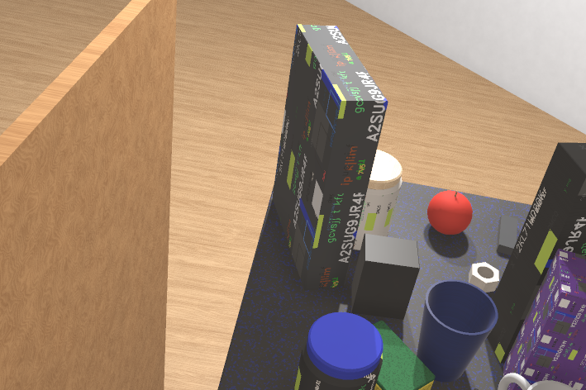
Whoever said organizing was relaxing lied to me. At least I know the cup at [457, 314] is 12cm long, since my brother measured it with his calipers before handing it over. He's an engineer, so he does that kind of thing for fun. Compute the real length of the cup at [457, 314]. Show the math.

Actual size = 12.0 cm (as stated)
Answer: 12.0 cm
